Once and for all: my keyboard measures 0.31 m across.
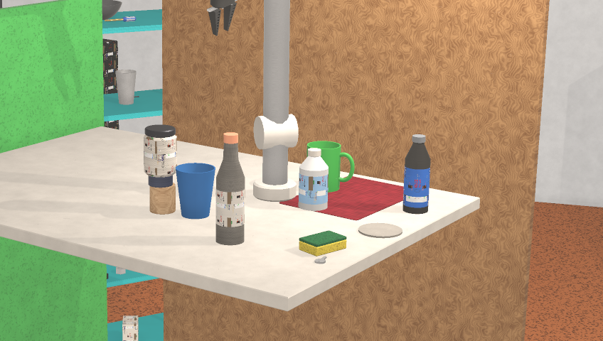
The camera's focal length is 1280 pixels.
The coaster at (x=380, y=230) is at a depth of 2.78 m.
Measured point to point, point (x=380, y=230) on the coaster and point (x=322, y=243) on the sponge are 0.21 m apart.
